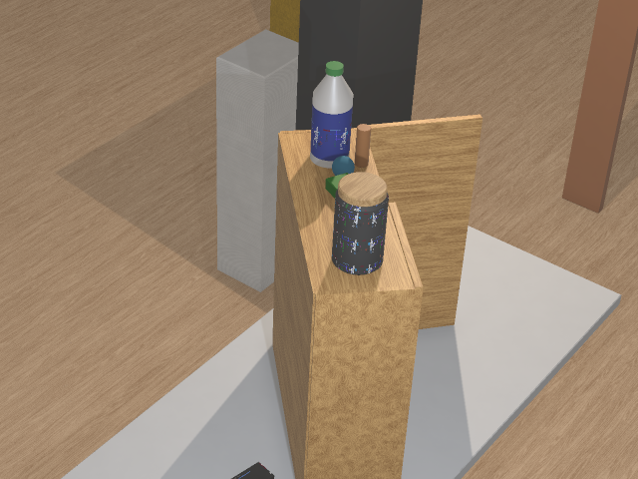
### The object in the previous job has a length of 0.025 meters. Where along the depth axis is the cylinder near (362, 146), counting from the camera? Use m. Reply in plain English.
About 2.3 meters from the camera.

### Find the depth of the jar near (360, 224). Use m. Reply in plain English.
Close to 2.02 meters.

